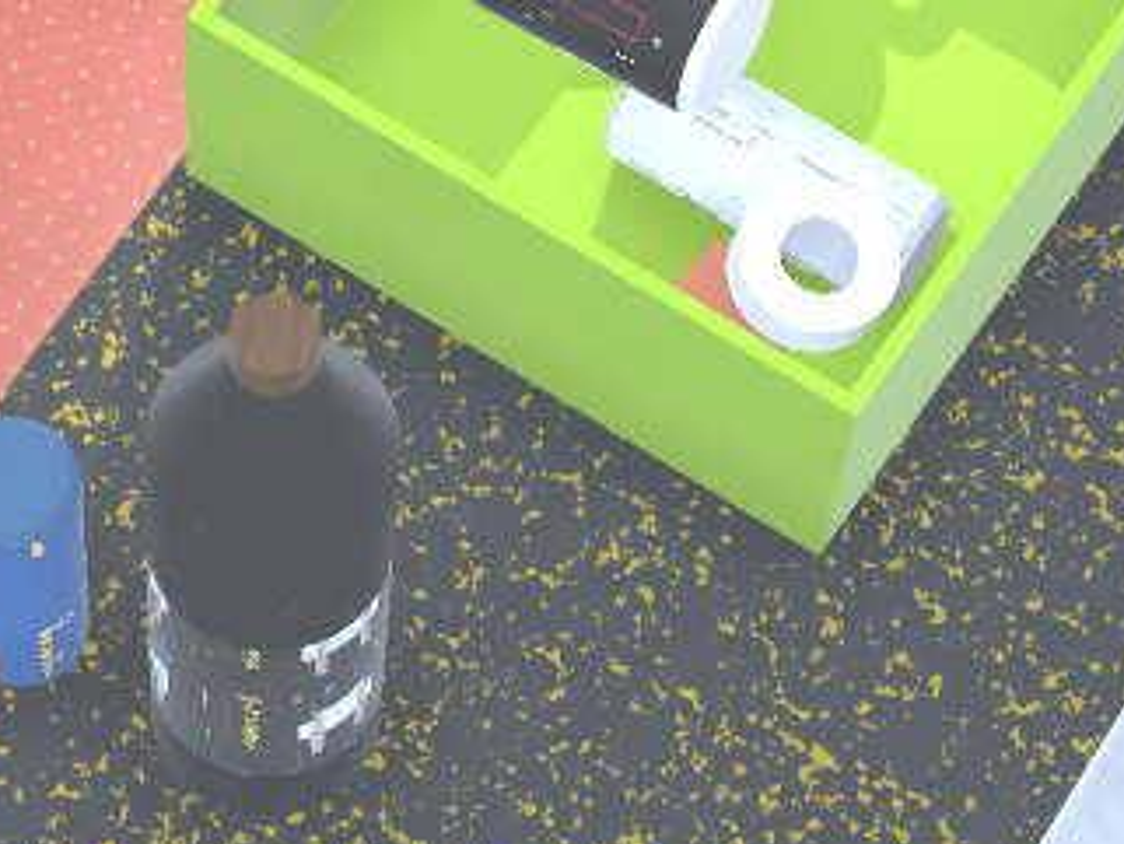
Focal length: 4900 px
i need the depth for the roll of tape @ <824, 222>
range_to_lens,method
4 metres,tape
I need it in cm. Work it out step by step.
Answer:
Depth ≈ 400.0 cm (from the question)
There's nothing to calculate: the depth is 400.0 cm.
